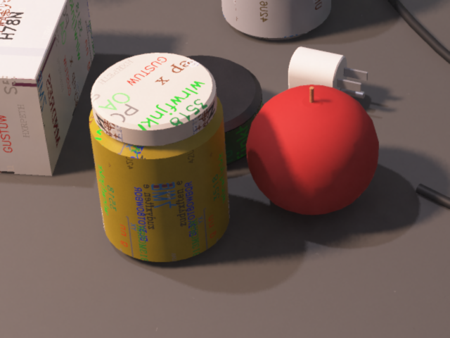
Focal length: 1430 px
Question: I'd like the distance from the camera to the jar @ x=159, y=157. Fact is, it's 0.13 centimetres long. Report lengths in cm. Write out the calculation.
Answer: 0.13 centimetres can't be right, so I'll go by the picture.
True size ≈ 12.2 cm
Edges: (152, 53), (165, 261)
Size in pixels = sqrt((165 - 152)^2 + (261 - 53)^2) = 208 px
Distance from the camera = focal length * true size / size in pixels = 1430 * 12.2 / 208 = 83.9 cm
